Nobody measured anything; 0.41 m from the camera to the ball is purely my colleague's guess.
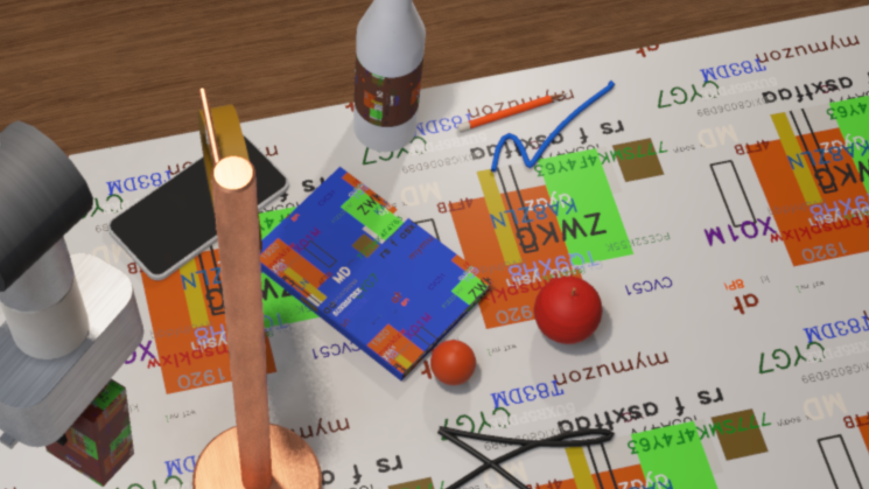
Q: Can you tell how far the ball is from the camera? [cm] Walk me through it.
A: Physical span ≈ 3.8 cm
Edge pixels: (431, 362), (475, 362)
Span in the image = 475 - 431 = 44 px
Focal length ≈ 1660 px
Depth = focal length * physical span / span in the image = 1660 * 3.8 / 44 = 143.4 cm
